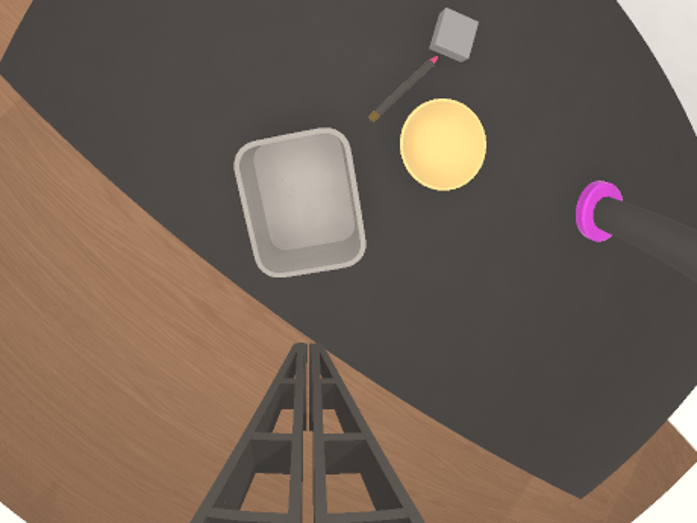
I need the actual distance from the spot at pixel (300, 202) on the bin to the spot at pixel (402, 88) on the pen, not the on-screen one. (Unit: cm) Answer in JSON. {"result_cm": 18.6}
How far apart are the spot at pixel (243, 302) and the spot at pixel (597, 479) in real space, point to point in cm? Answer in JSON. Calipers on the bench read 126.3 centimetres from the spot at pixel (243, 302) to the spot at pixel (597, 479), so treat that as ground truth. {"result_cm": 126.3}
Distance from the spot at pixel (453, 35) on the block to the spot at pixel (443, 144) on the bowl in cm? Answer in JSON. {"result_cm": 13.5}
